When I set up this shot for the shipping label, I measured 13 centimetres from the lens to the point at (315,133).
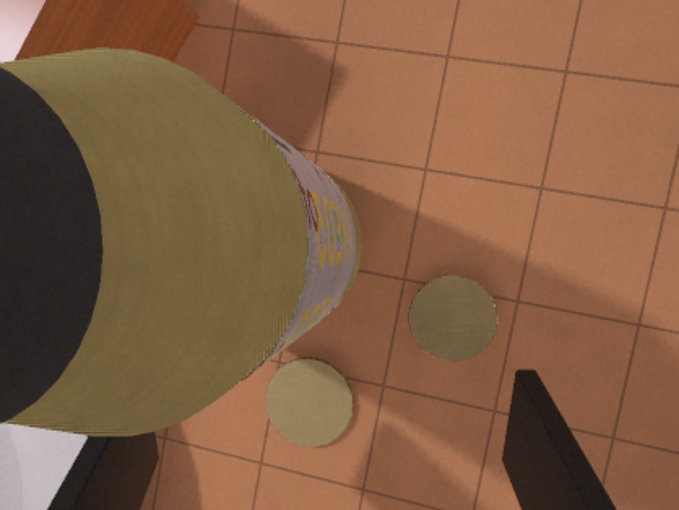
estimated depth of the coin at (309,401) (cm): 13
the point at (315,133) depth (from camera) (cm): 13
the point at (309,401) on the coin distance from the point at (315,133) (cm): 6
